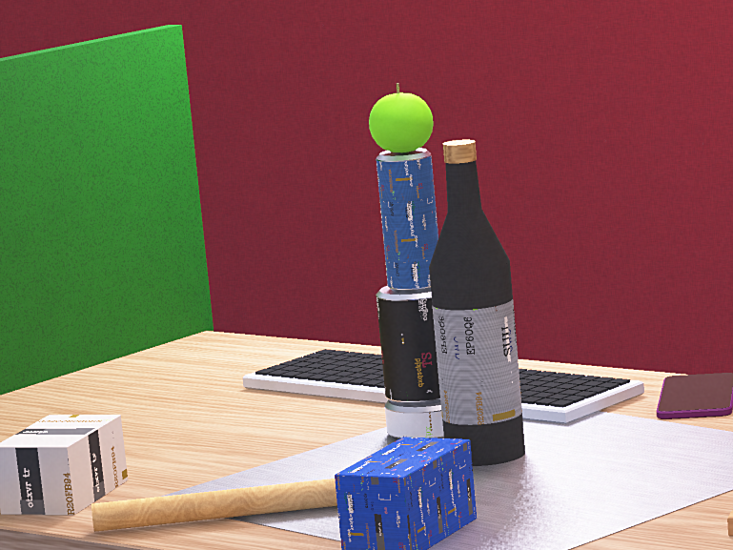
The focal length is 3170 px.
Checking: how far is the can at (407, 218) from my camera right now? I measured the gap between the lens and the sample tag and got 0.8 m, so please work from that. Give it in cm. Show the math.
Actual size ≈ 13.5 cm
Opposite edges: (403, 153), (415, 291)
Apparent size = √((415 − 403)² + (291 − 153)²) = 139 px
Depth = focal length × actual size ÷ apparent size = 3170 × 13.5 ÷ 139 = 307.9 cm
